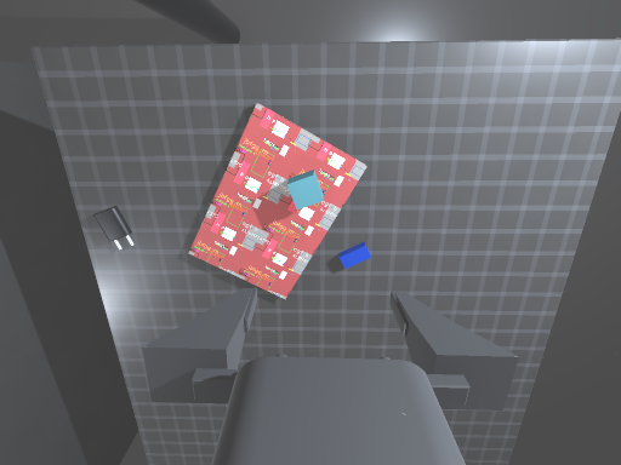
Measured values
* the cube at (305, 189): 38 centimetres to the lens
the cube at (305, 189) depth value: 38 centimetres.
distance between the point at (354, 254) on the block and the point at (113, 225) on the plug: 32 centimetres.
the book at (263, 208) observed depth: 42.4 centimetres.
